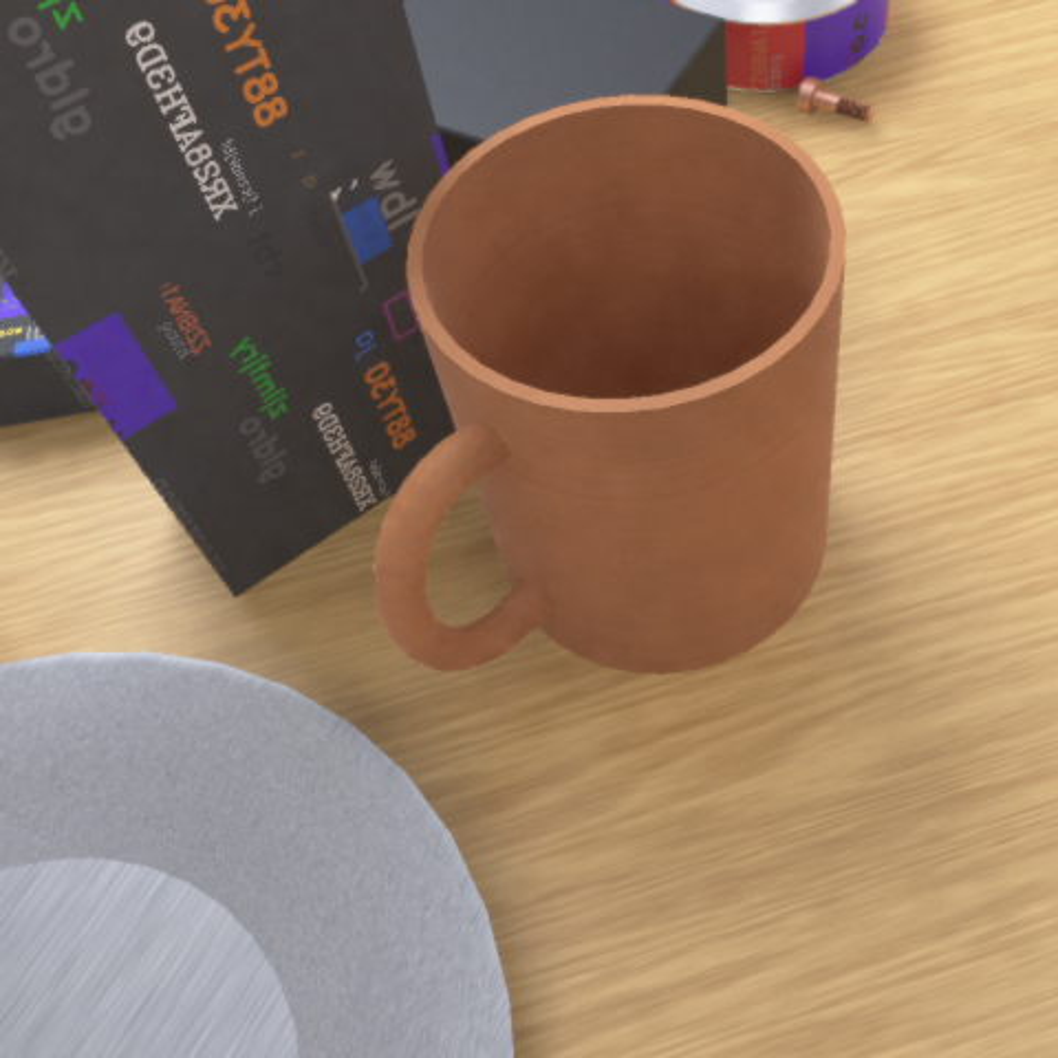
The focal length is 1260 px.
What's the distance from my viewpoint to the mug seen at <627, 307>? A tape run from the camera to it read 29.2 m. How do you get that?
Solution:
29.2 m can't be right, so I'll go by the picture.
True size ≈ 13.3 cm
Opposite edges: (593, 661), (631, 96)
Apparent size = √((631 − 593)² + (661 − 96)²) = 566 px
Distance = focal length × true size ÷ apparent size = 1260 × 13.3 ÷ 566 = 29.6 cm
